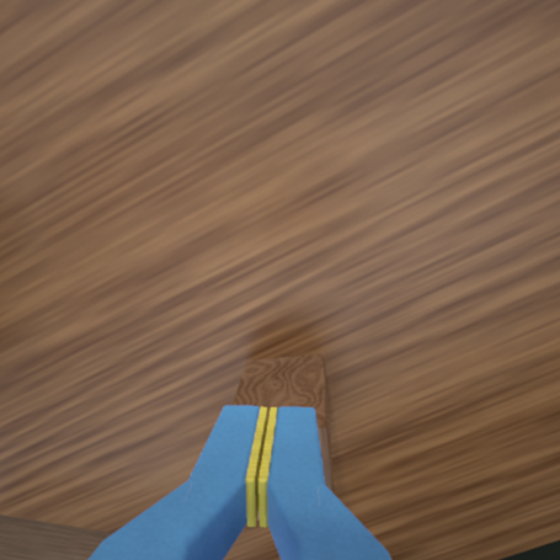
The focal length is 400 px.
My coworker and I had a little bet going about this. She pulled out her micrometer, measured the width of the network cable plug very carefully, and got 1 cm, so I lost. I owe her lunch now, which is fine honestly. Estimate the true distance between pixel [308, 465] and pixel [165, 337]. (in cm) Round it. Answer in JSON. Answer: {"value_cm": 14}
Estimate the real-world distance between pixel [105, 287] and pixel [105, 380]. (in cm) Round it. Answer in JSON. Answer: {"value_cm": 5}
